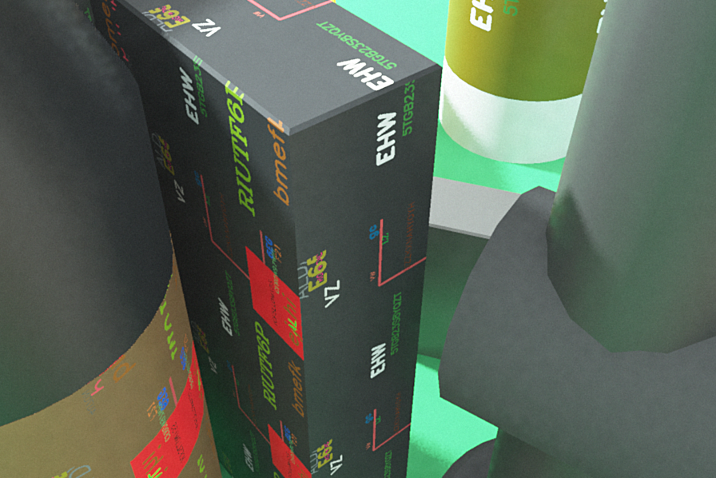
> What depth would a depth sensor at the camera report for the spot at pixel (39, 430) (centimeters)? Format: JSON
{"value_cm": 13.8}
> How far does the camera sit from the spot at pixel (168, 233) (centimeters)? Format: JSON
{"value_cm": 15.9}
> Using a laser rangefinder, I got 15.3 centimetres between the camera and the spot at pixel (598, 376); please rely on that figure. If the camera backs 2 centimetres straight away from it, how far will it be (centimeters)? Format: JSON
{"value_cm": 17.3}
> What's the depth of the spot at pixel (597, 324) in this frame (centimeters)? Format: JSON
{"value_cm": 15.1}
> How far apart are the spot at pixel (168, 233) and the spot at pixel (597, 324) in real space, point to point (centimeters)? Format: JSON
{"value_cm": 8.5}
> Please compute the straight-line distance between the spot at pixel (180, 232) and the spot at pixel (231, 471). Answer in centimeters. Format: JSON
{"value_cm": 11.3}
